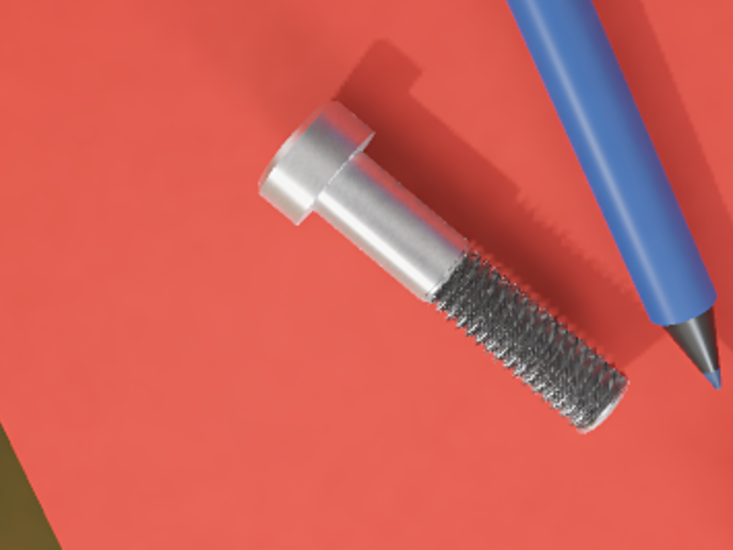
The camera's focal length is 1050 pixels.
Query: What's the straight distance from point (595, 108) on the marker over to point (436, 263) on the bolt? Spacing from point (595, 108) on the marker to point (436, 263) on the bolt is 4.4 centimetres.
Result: 4.4 centimetres
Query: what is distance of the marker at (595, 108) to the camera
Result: 18.8 centimetres
